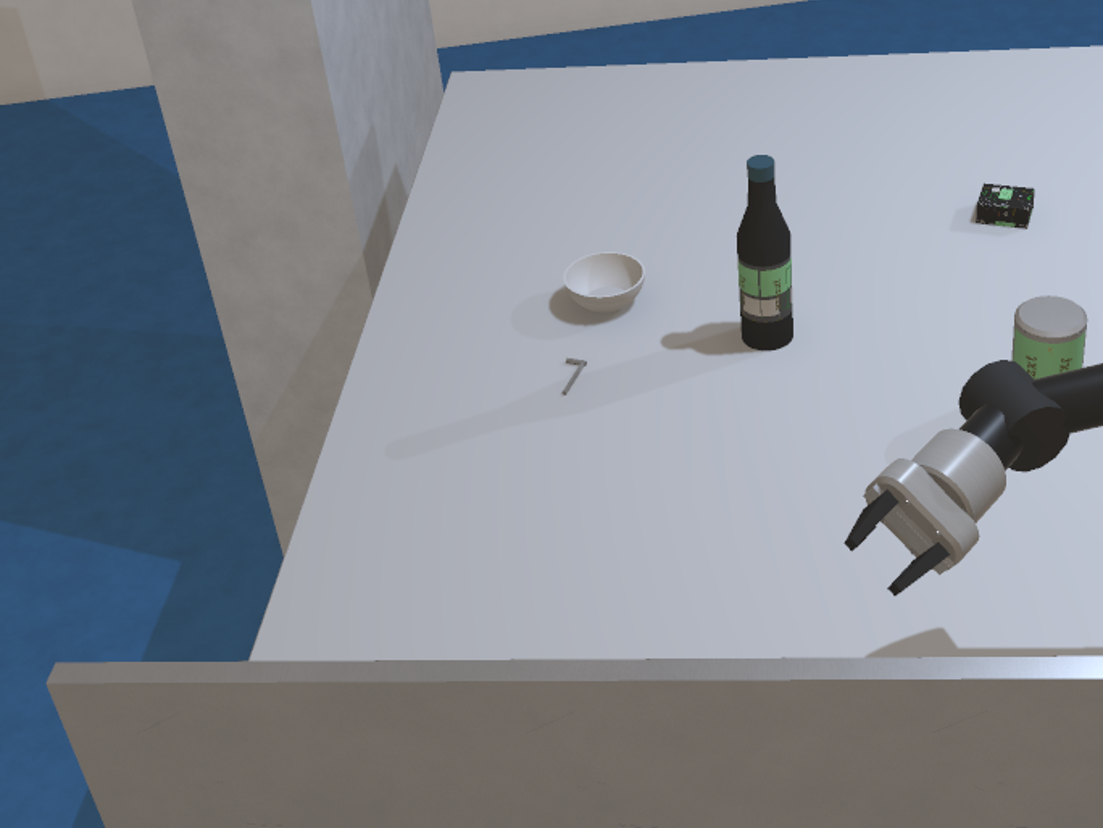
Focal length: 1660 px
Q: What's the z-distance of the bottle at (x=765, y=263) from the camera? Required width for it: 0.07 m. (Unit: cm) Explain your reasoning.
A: Real size ≈ 5.9 cm
Opposite edges: (737, 253), (790, 251)
Apparent size = √((790 − 737)² + (253 − 251)²) = 53 px
Depth = focal length × real size / apparent size = 1660 × 5.9 / 53 = 184.8 cm
